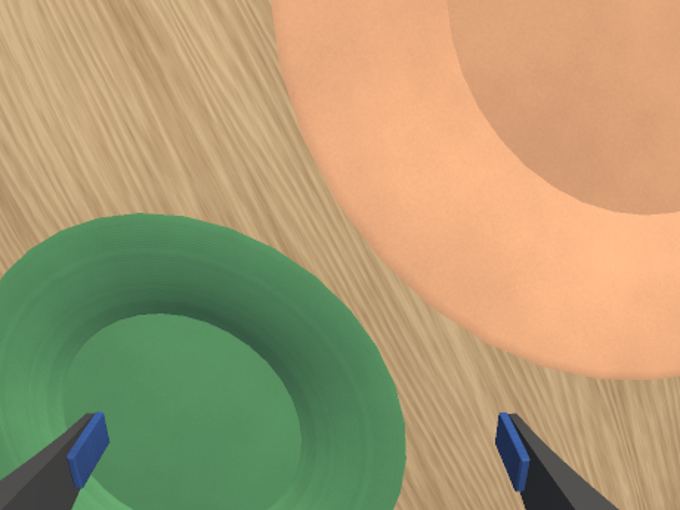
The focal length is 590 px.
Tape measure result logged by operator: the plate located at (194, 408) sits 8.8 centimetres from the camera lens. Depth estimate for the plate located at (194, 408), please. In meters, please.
0.088 m

